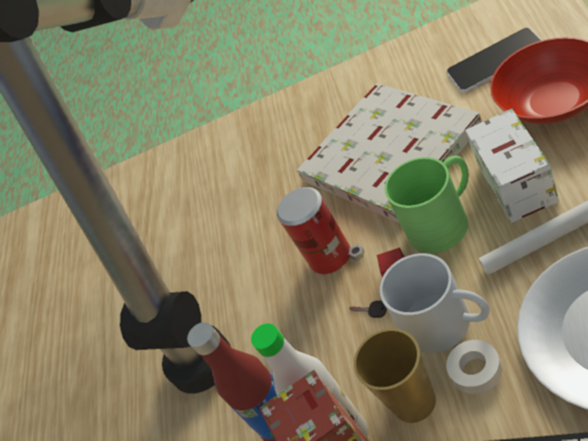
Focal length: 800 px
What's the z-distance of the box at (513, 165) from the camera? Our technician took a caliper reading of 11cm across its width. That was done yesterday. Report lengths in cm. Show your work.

Physical span = 11.0 cm (given)
Edge pixels: (487, 180), (540, 150)
Span in pixels = sqrt((540 - 487)**2 + (180 - 150)**2) = 61 px
Depth = focal length * physical span / span in pixels = 800 * 11.0 / 61 = 144.3 cm
